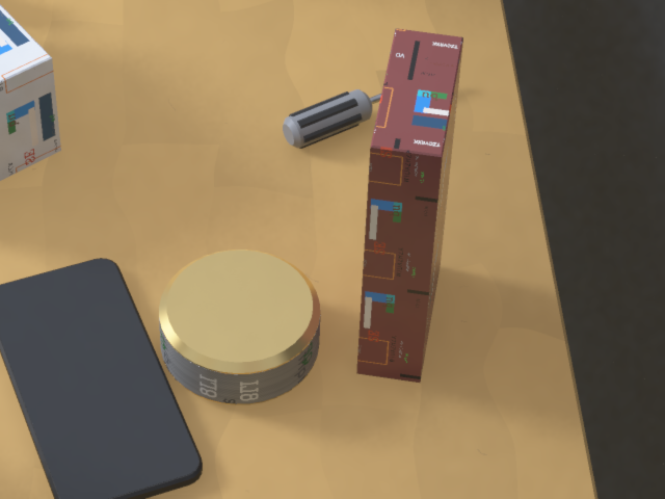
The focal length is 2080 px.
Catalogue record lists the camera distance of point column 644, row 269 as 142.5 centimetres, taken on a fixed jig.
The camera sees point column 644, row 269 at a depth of 142.5 centimetres.
